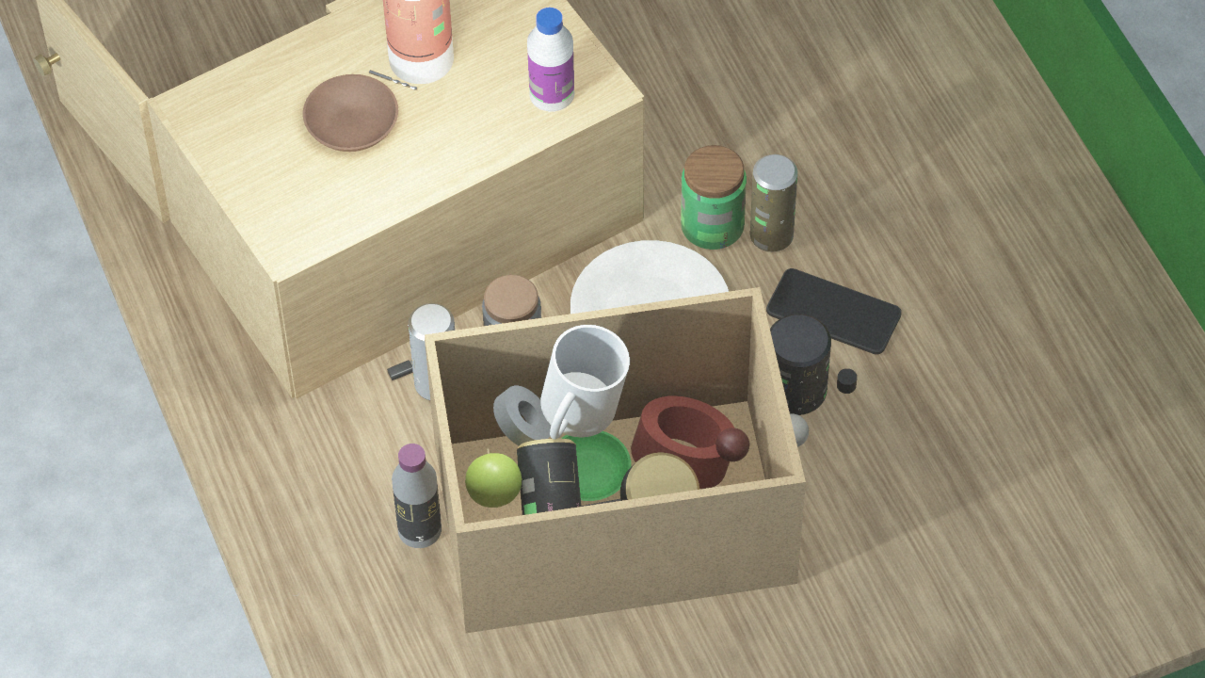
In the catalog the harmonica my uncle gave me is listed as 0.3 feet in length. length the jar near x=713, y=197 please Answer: Approx. 0.4 feet.
